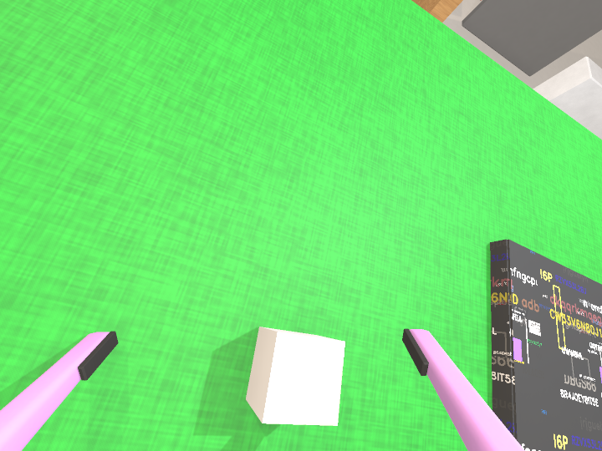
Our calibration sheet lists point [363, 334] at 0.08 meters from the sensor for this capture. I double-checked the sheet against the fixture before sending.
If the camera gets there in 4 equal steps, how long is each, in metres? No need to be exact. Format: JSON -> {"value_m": 0.02}
